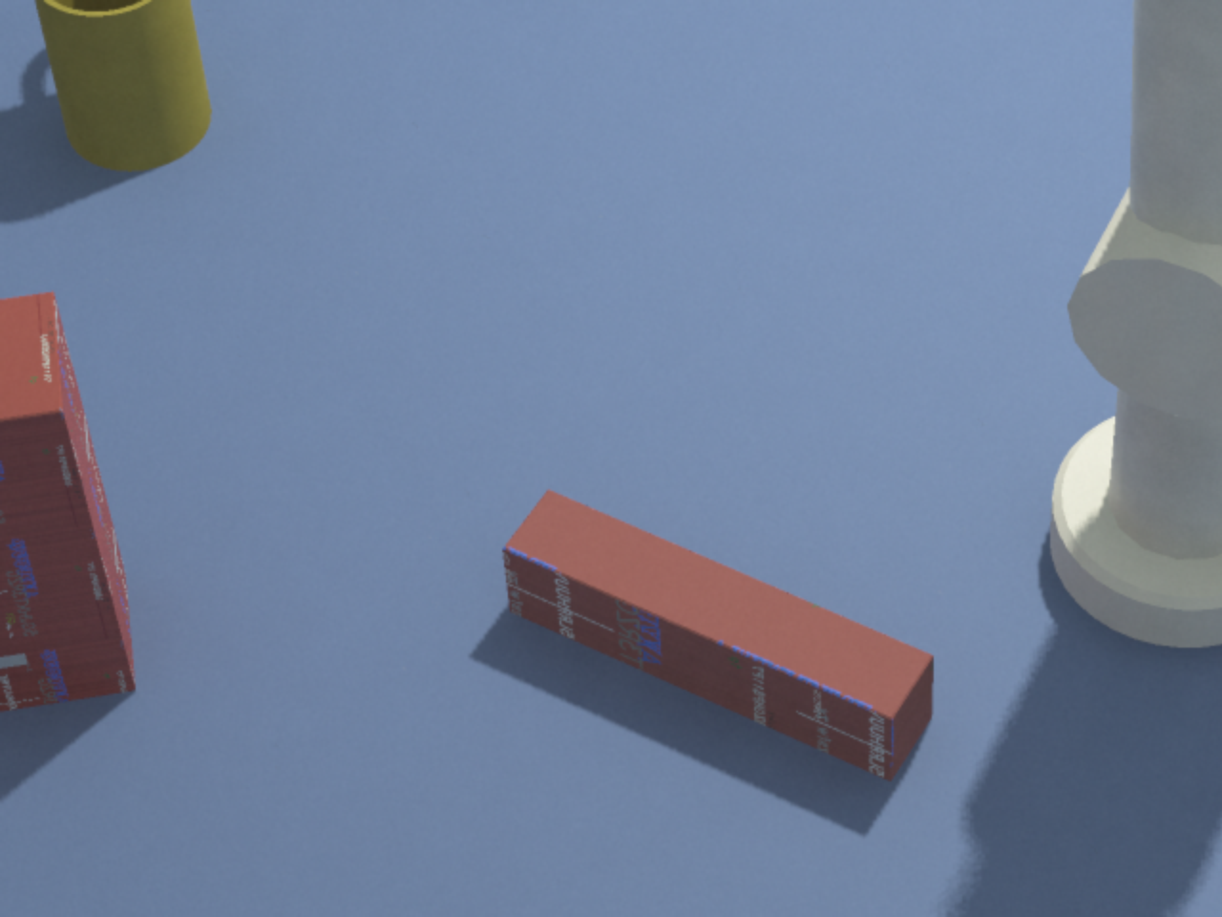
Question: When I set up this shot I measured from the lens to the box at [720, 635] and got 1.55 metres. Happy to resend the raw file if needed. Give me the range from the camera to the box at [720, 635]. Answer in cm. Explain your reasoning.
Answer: Depth ≈ 155.0 cm (given)
So the depth is 155.0 cm.
